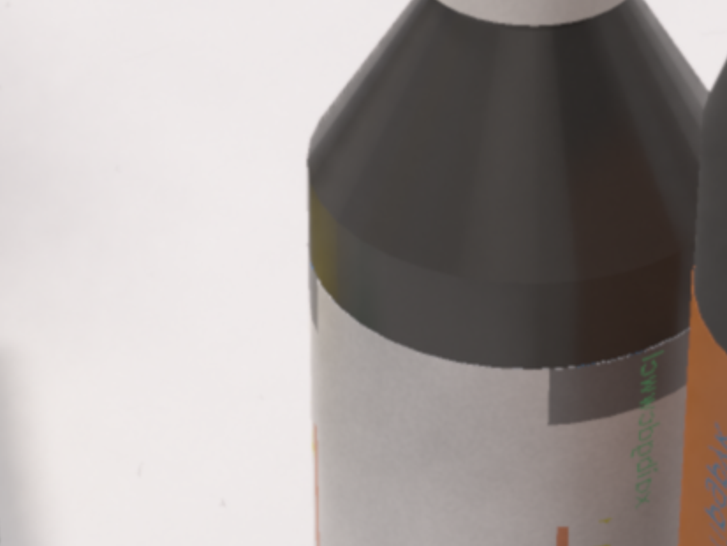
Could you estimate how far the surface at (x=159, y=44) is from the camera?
Estimated at 71.6 cm.
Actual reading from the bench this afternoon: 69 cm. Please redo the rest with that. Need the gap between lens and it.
Depth: 69 cm.
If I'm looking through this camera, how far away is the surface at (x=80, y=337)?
61.3 cm from the camera.
